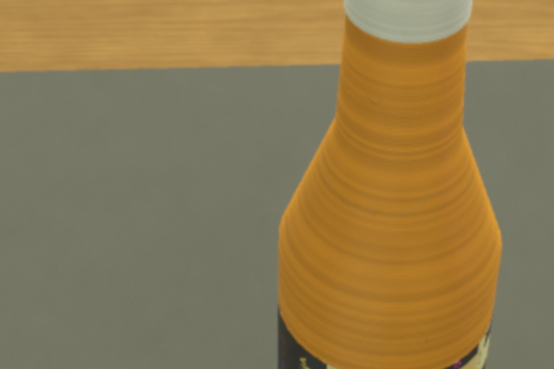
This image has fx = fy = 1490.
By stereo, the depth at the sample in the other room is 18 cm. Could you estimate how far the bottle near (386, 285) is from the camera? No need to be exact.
37 cm
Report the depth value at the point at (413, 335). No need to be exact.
38 cm
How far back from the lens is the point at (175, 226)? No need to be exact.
60 cm
